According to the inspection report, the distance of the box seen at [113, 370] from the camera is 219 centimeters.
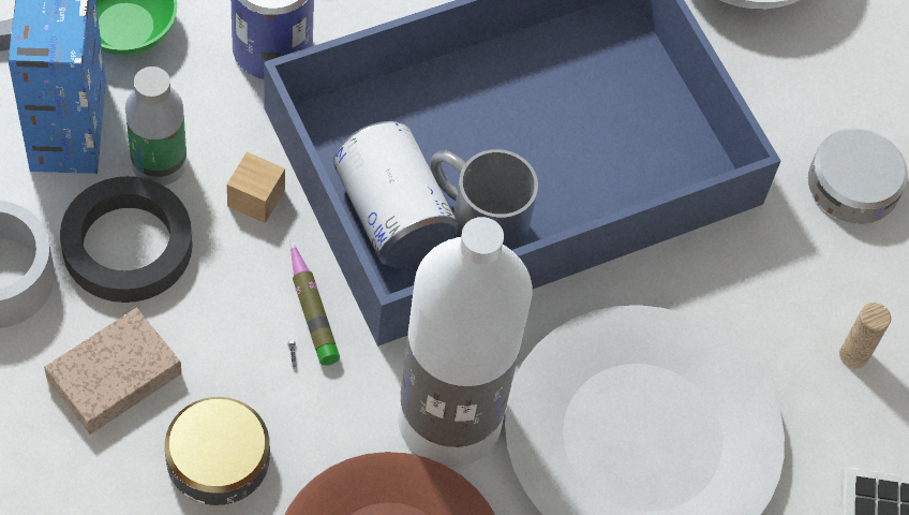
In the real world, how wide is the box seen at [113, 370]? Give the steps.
Distance = 219.0 cm (as stated)
Opposite edges: (64, 402), (161, 338)
Span in the image = sqrt((161 - 64)^2 + (402 - 338)^2) = 116 px
Focal length ≈ 2050 px
Real span = distance * span in the image / focal length = 219.0 * 116 / 2050 = 12.4 cm
